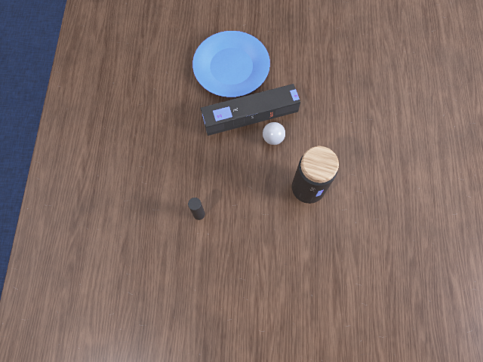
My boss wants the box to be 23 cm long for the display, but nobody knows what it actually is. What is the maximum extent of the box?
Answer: 18.4 cm.
